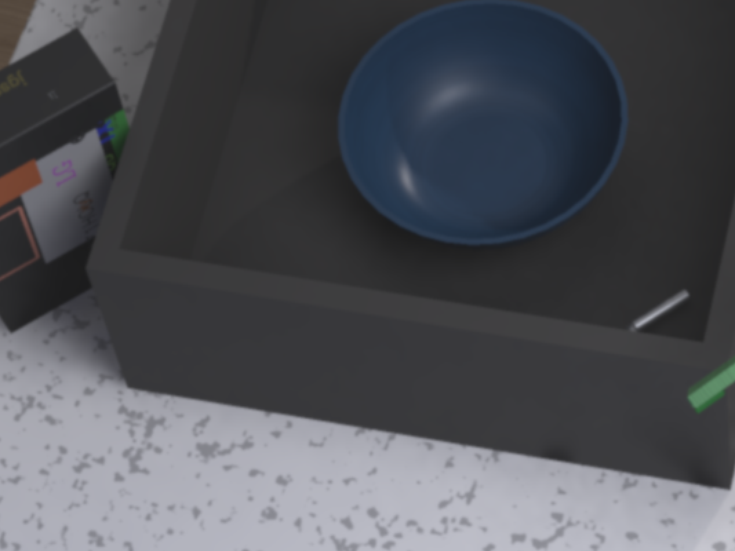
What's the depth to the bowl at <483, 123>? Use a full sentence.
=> The camera sees the bowl at <483, 123> at a depth of 179 centimeters.
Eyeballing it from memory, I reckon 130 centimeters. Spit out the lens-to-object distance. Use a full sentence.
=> The bowl at <483, 123> sits 179 centimeters from the camera.
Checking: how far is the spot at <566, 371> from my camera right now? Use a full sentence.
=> The spot at <566, 371> has a depth from the camera of 162 centimeters.
